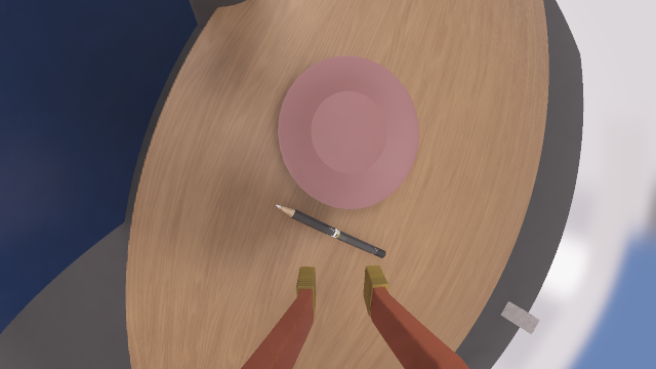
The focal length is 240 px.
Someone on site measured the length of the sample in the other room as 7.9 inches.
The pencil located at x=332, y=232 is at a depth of 9.1 inches.
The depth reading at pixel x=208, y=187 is 7.7 inches.
